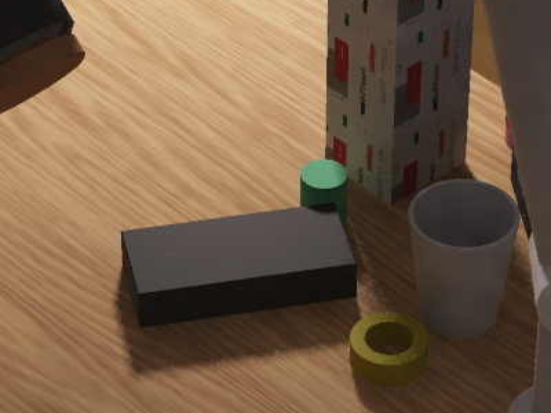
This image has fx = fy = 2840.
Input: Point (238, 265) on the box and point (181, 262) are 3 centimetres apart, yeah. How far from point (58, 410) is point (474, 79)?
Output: 35 centimetres.
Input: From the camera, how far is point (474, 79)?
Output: 163 centimetres.
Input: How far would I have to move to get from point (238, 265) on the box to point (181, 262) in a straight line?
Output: 3 centimetres.
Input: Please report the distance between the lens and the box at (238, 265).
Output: 147 centimetres.
